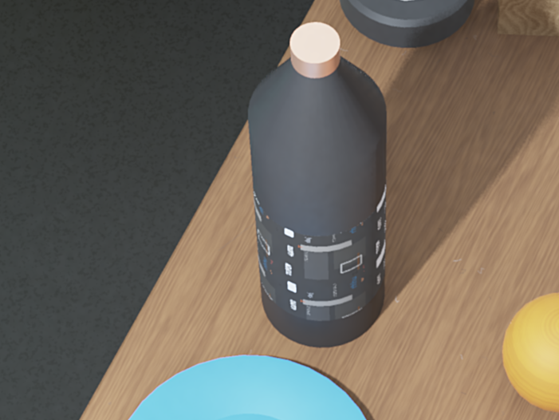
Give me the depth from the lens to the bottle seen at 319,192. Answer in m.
1.58 m
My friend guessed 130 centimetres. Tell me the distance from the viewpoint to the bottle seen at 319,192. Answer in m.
1.58 m
